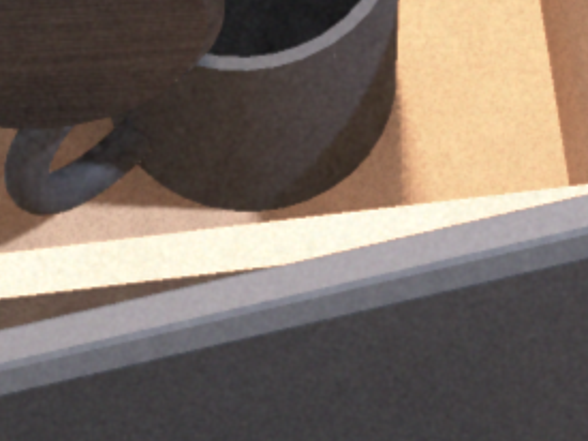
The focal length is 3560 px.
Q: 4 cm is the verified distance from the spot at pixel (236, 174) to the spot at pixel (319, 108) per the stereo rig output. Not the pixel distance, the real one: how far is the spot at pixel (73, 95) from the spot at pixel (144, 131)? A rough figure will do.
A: 10 cm
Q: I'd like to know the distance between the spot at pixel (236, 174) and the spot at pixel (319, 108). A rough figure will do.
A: 4 cm
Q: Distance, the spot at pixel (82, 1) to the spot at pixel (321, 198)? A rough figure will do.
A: 17 cm
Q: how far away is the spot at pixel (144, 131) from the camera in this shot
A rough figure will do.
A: 92 cm
